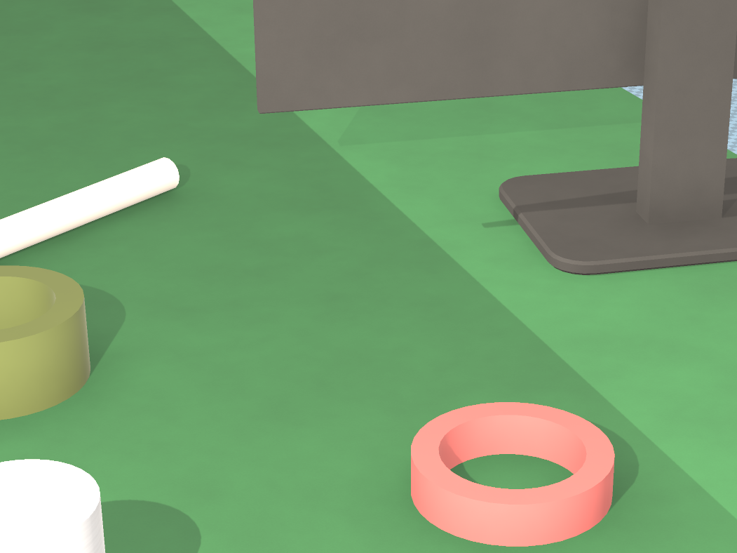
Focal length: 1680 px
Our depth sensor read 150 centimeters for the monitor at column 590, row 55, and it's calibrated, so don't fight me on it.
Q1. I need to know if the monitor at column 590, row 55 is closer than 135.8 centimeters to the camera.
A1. no

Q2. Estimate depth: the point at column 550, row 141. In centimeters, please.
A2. 179.2 centimeters

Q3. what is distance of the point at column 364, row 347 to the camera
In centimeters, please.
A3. 134.7 centimeters

